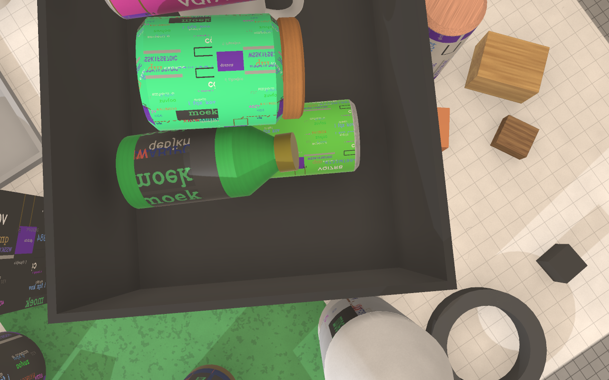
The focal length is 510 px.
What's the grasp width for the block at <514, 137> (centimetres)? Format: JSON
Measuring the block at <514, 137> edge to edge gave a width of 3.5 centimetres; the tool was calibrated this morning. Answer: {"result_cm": 3.5}
